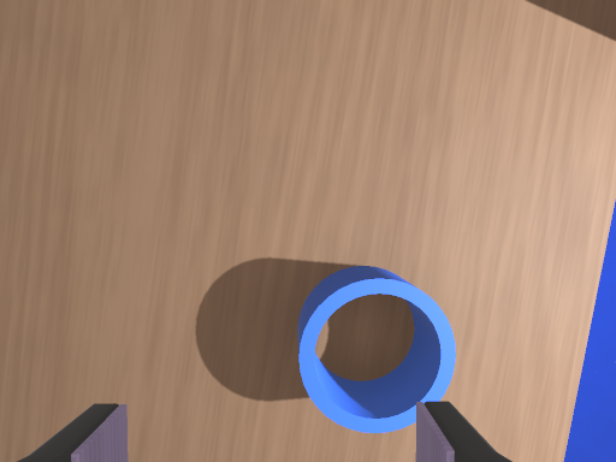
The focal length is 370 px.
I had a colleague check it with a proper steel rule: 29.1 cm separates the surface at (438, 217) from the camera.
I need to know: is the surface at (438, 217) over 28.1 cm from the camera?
Yep.

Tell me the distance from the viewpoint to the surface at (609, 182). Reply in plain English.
In camera coordinates, the surface at (609, 182) has a depth of 29.5 cm.

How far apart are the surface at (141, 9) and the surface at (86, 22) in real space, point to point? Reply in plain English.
The surface at (141, 9) and the surface at (86, 22) are 4.1 cm apart.

